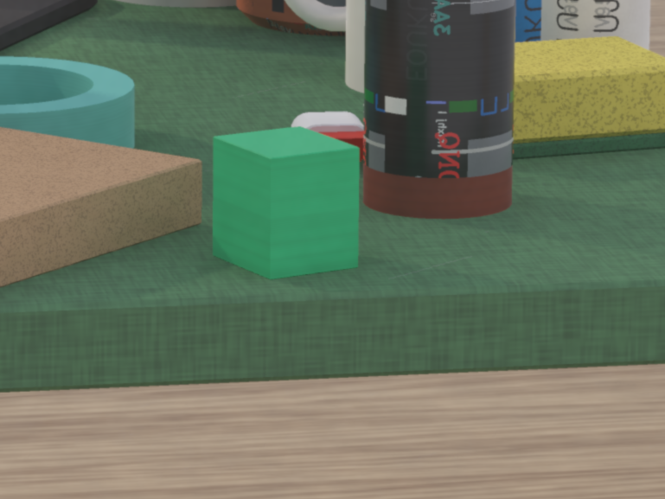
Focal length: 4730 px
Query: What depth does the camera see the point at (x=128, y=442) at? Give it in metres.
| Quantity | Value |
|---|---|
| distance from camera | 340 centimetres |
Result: 3.4
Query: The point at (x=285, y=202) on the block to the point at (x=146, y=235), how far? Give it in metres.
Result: 0.06
